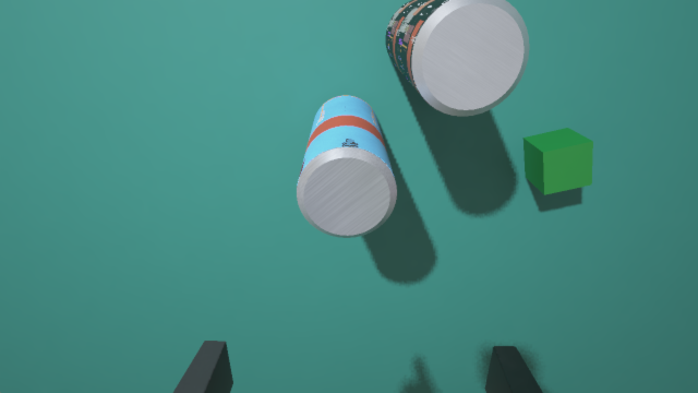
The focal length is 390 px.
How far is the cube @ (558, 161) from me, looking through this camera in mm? 300
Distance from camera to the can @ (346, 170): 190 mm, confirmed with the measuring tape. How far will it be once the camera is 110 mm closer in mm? 80
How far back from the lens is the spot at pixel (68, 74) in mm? 293
